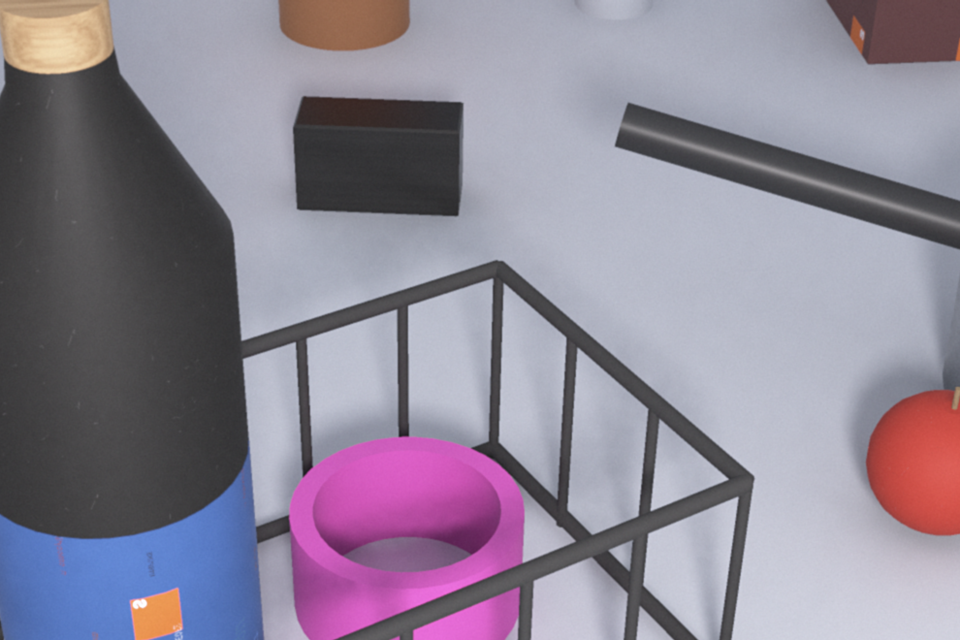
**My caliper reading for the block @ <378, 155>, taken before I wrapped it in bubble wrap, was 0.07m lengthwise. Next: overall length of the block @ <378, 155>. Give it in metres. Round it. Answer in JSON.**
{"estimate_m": 0.07}

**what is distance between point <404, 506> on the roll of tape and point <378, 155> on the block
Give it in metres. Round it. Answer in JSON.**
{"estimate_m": 0.21}

